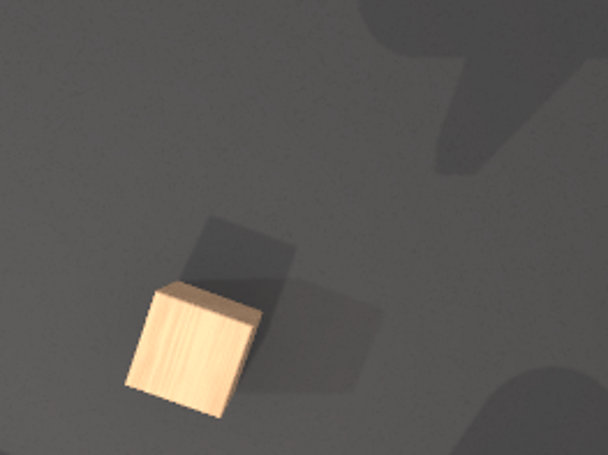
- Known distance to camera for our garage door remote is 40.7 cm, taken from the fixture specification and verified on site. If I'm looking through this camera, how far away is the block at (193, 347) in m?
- 0.225 metres
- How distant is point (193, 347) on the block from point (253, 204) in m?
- 0.058 metres
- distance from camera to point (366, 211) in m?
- 0.254 metres
